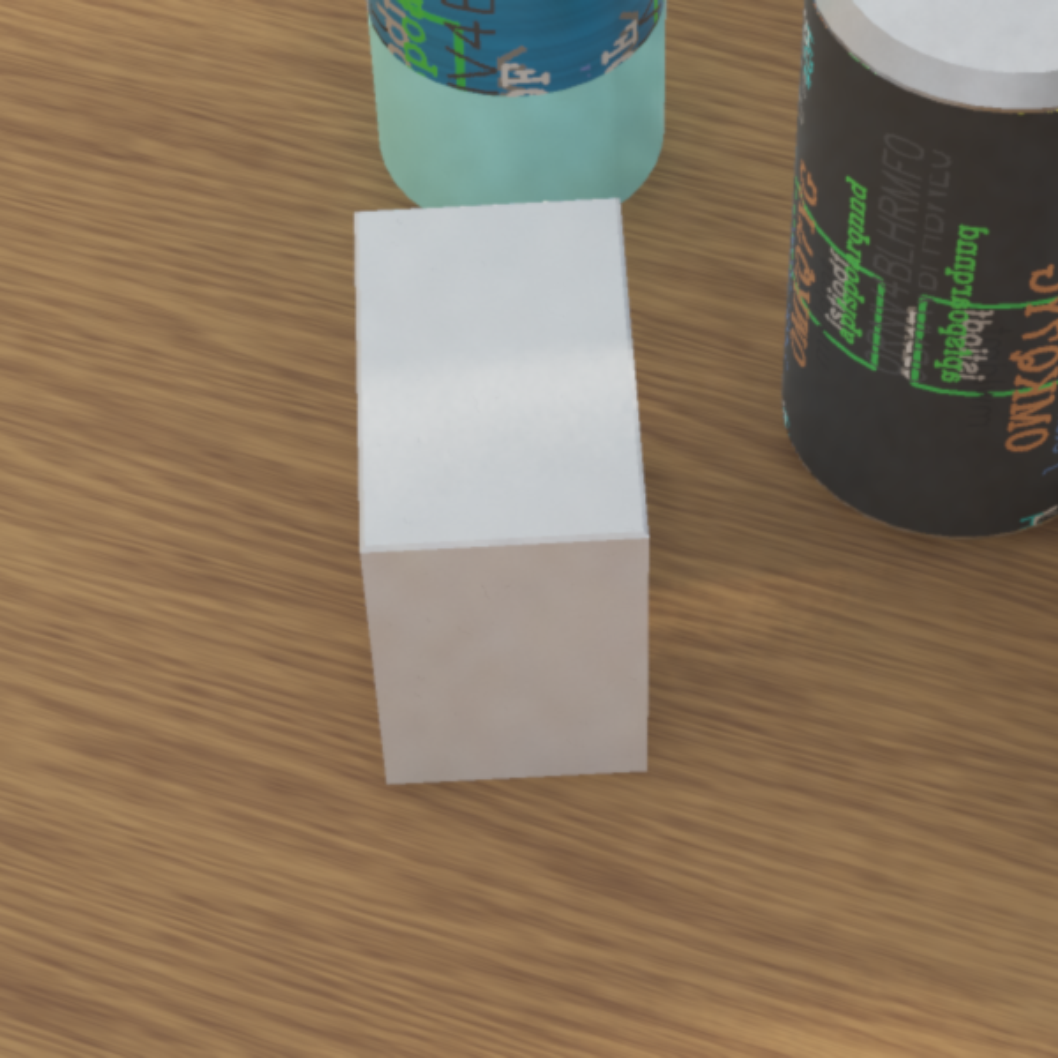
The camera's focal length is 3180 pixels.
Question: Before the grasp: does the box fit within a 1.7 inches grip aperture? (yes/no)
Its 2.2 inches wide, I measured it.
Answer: No

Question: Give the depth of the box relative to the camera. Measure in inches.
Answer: Depth: 24.8 inches.

